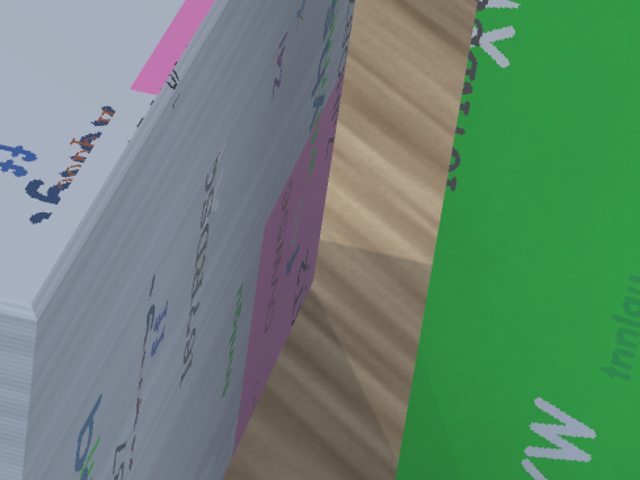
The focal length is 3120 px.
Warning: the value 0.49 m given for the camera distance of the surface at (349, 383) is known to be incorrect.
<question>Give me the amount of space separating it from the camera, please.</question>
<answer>0.355 m.</answer>
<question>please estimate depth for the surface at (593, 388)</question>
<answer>0.3 m.</answer>
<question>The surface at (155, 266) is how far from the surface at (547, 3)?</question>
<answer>0.046 m.</answer>
